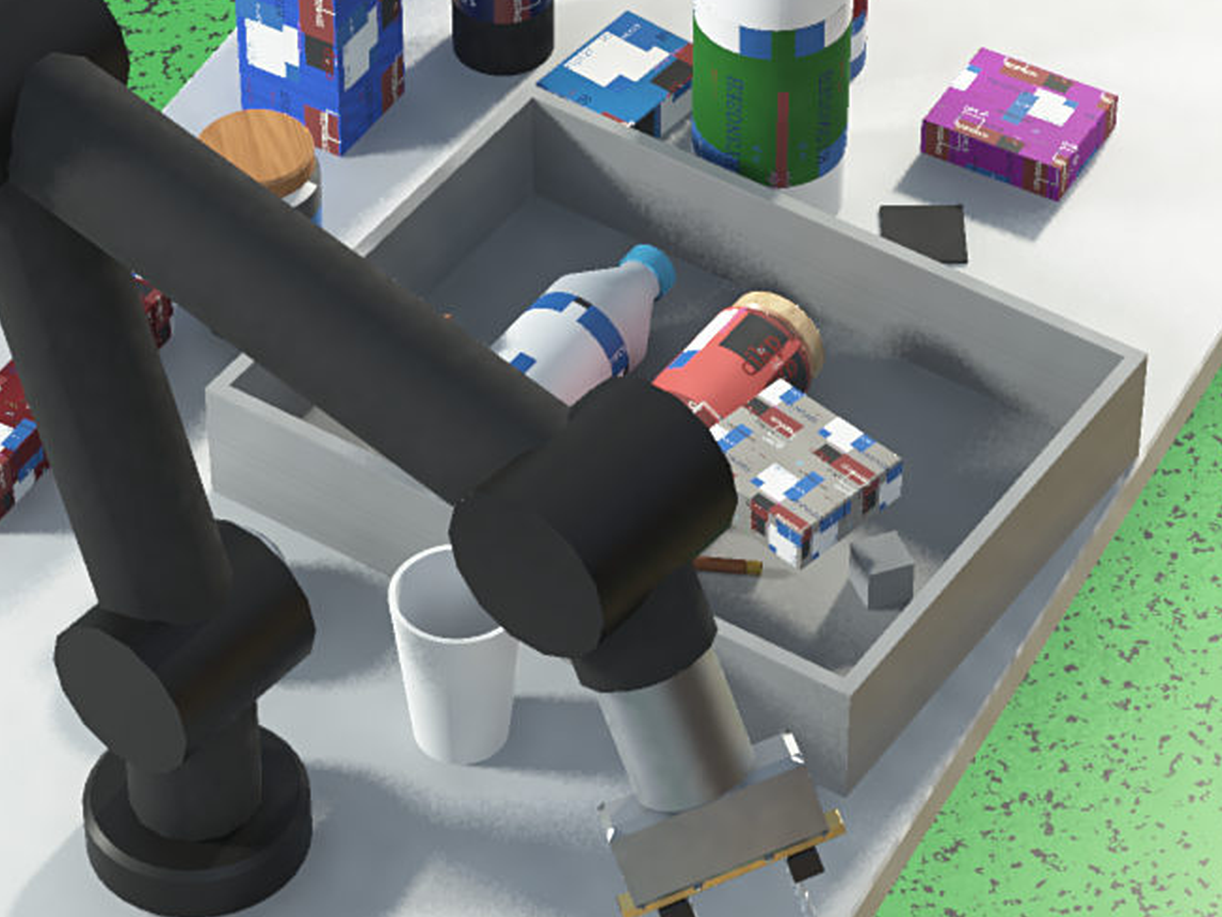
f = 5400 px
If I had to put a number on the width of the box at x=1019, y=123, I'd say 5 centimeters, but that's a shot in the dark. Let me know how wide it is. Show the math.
Distance ≈ 309.5 cm
Opposite edges: (942, 96), (1096, 152)
Apparent size = √((1096 - 942)² + (152 - 96)²) = 164 px
Actual size = distance · apparent size / focal length = 309.5 · 164 / 5400 = 9.4 cm
